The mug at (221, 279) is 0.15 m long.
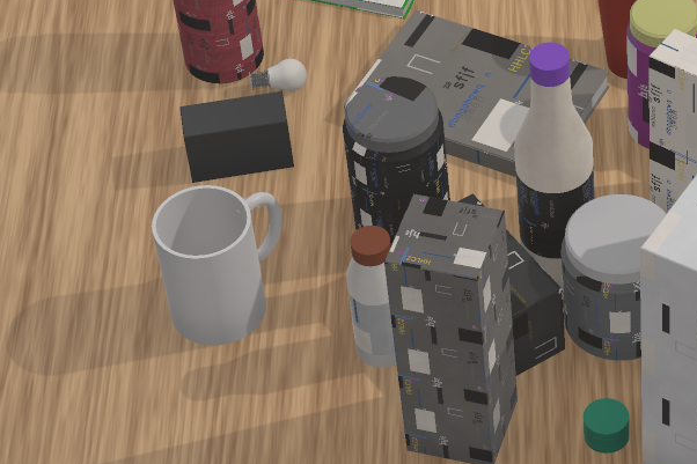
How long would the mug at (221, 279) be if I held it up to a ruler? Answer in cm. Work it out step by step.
Real size ~ 15.0 cm (given)
There's nothing to calculate: the length is 15.0 cm.
